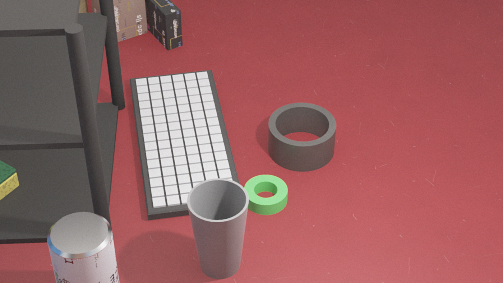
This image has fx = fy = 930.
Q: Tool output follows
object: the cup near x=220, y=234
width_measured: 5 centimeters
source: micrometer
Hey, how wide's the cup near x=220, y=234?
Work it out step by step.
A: True span = 5.0 cm (from the question)
So the width is 5.0 cm.
